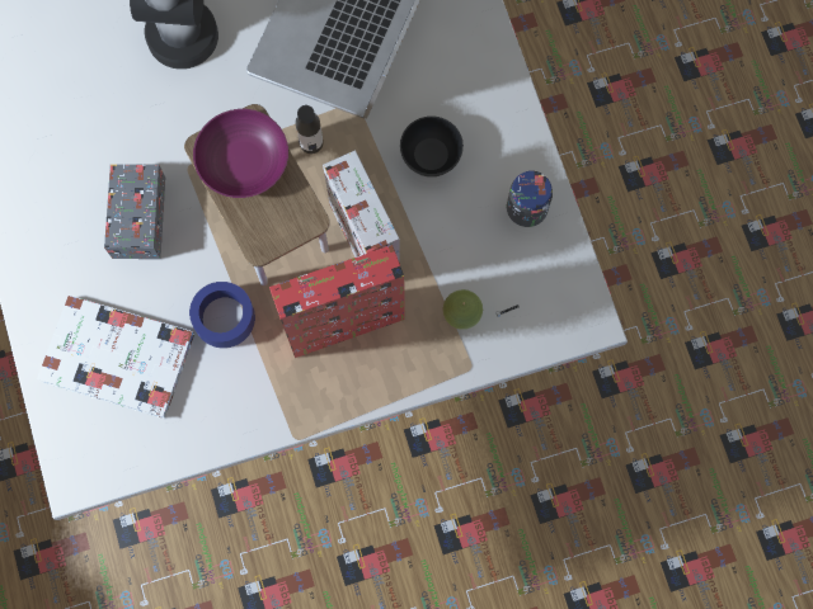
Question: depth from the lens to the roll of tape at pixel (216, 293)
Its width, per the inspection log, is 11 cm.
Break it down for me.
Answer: Physical size: about 11.0 cm (from the question)
Edges: (189, 314), (254, 314)
Size in pixels = 254 - 189 = 65 px
Focal length: about 1340 px
Distance from the camera = focal length * physical size / size in pixels = 1340 * 11.0 / 65 = 226.8 cm
